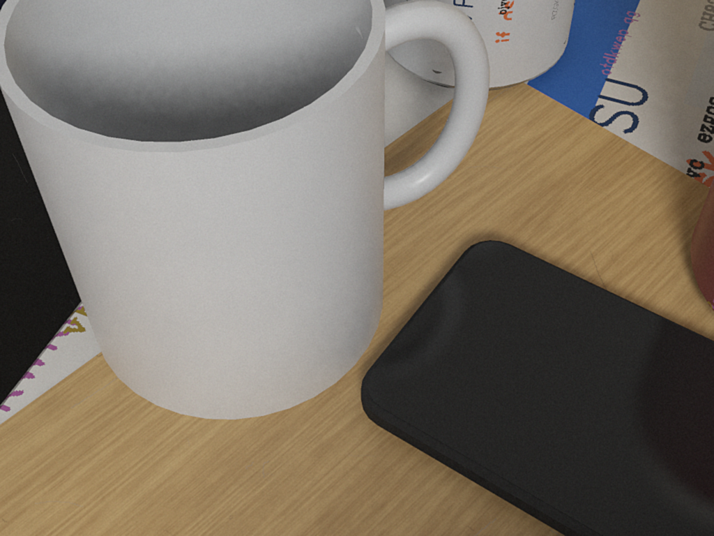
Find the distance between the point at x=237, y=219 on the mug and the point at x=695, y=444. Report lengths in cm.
13.8cm
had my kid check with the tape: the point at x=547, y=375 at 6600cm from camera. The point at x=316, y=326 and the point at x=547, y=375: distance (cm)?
6.8cm
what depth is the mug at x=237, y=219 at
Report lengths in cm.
21.4cm
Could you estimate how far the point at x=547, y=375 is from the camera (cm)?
About 27.3cm, going by the photo. Is 6600cm a typo?
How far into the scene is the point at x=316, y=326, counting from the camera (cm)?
25.6cm
